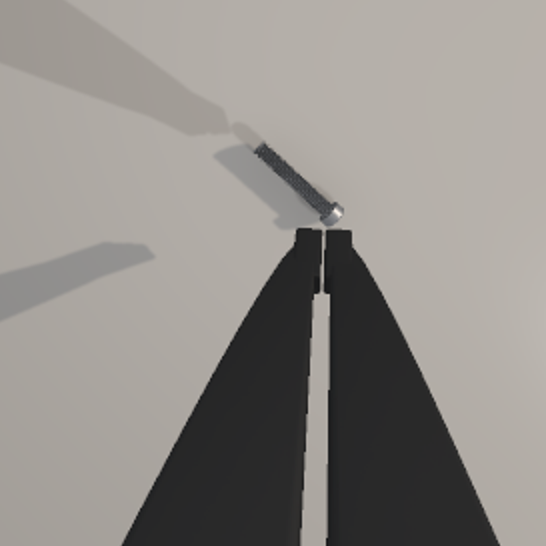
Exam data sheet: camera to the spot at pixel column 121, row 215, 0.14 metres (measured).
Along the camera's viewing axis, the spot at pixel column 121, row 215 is 0.14 metres out.
